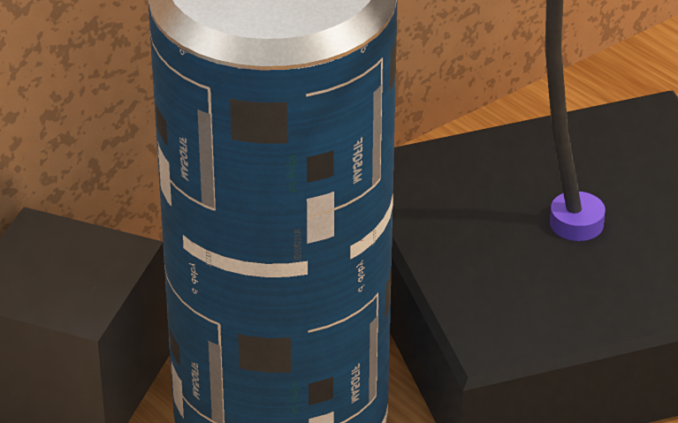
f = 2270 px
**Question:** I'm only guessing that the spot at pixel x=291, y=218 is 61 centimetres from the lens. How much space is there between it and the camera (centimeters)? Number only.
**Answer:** 48.9

